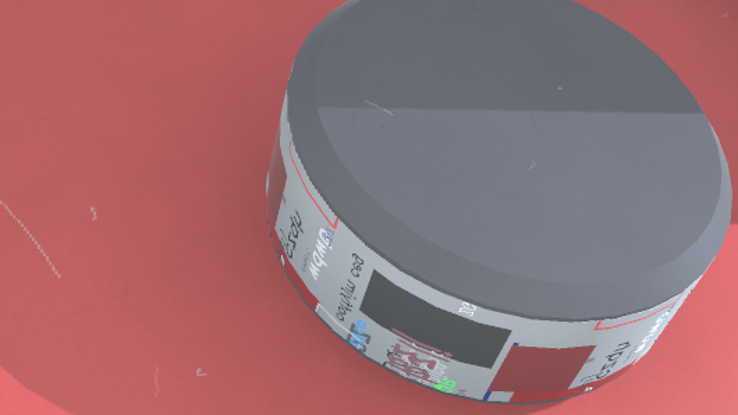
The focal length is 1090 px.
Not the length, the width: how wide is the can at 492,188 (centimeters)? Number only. 8.1
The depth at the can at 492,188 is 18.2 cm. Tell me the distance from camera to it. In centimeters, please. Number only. 18.2
